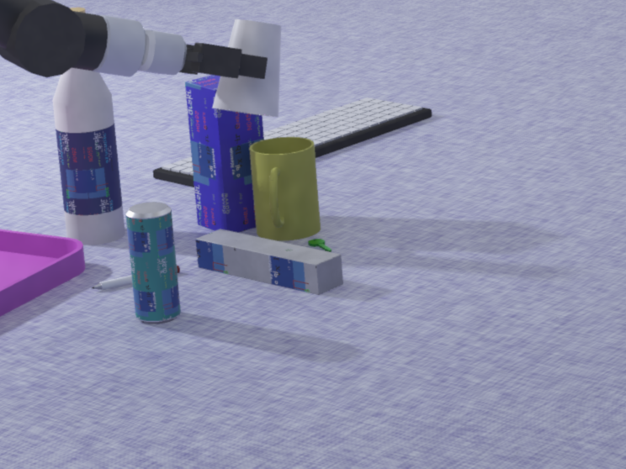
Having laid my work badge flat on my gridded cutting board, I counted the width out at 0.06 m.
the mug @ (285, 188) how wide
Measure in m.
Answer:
0.08
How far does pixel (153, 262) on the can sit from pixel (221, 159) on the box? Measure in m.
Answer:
0.33
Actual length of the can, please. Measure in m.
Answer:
0.14
